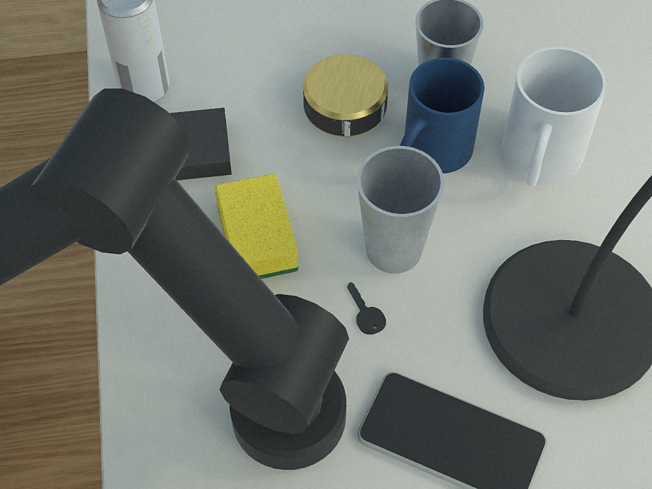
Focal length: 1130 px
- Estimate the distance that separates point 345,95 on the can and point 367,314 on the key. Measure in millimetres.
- 232 millimetres
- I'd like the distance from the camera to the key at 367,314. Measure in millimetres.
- 1016 millimetres
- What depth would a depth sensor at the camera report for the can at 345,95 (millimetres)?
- 1111 millimetres
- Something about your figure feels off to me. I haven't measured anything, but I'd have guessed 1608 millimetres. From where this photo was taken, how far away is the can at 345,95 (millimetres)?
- 1111 millimetres
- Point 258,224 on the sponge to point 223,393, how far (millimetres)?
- 210 millimetres
